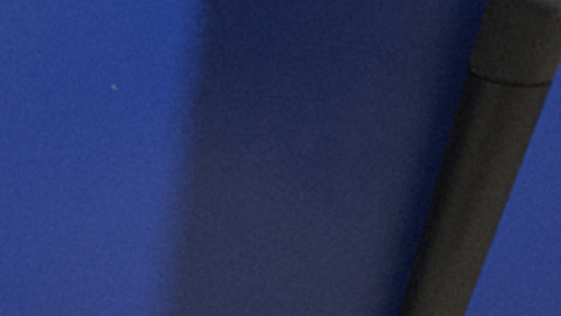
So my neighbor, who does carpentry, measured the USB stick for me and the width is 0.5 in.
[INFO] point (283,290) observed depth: 6 in
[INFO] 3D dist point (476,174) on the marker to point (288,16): 2 in
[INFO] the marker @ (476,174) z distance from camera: 4.8 in
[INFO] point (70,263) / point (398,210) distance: 3.5 in
